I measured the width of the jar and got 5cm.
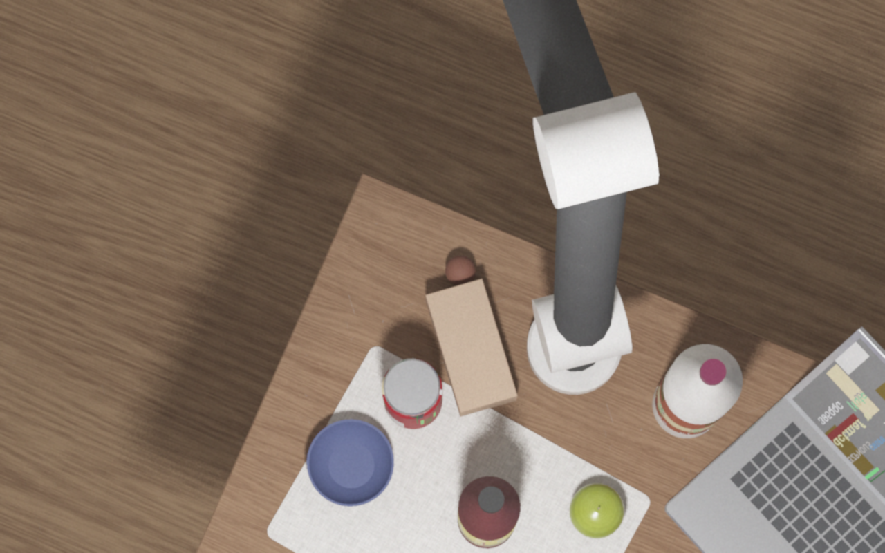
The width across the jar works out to 5cm.
